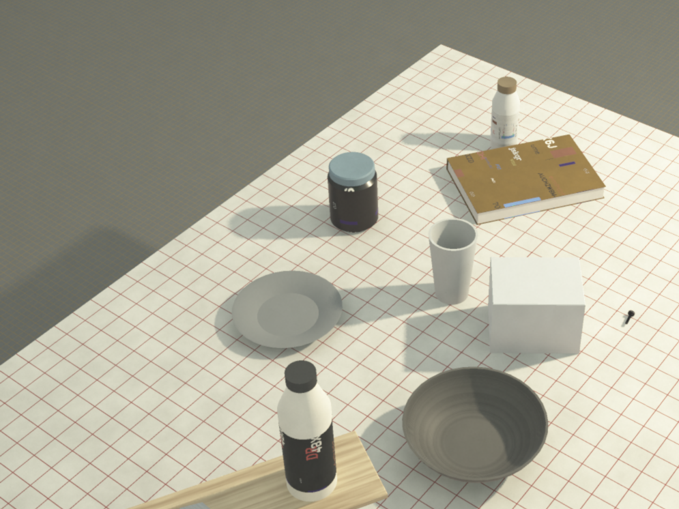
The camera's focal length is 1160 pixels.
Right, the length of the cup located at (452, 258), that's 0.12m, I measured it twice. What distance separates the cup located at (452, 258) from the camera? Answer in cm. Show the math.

Real size ~ 12.0 cm, as given
Endpoints: (453, 218), (453, 304)
Size in pixels = 304 - 218 = 86 px
Depth = focal length * real size / size in pixels = 1160 * 12.0 / 86 = 161.9 cm
